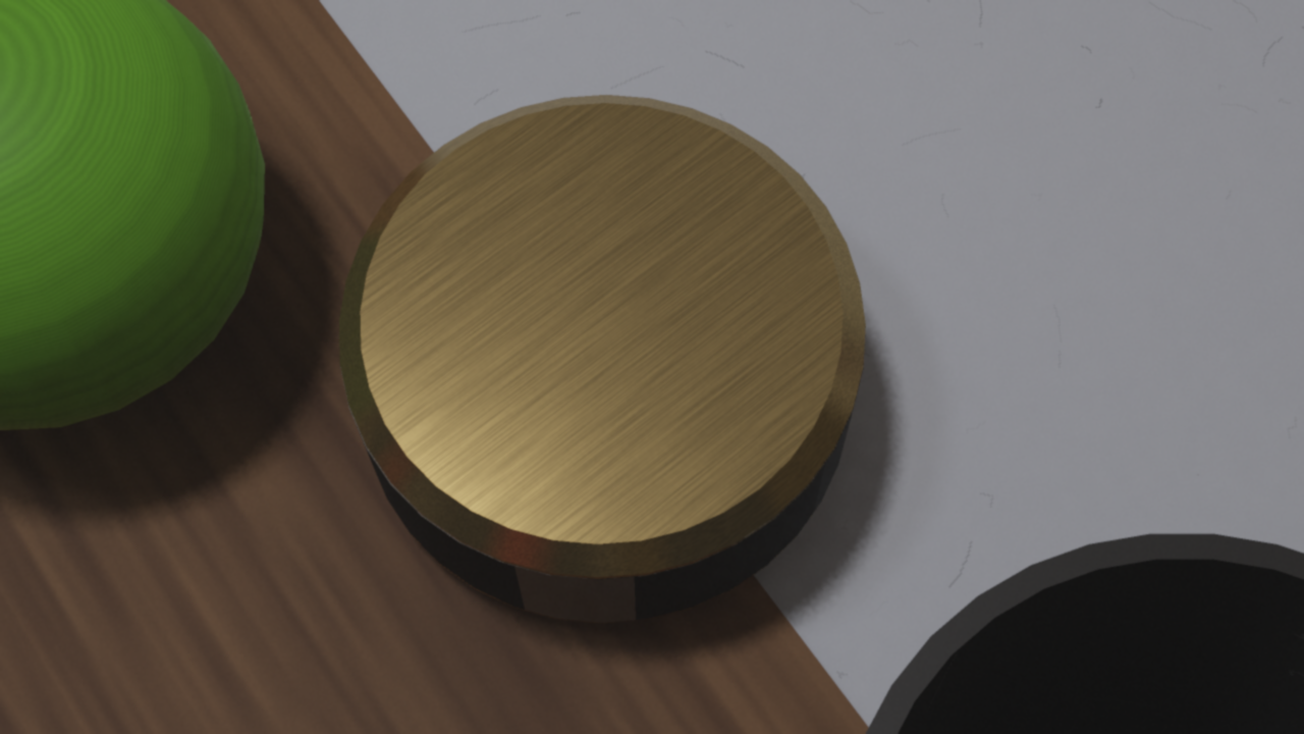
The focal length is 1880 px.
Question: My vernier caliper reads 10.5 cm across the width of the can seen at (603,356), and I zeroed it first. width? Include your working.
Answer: Real size = 10.5 cm (as stated)
No estimate is needed, so the answer is 10.5 cm.
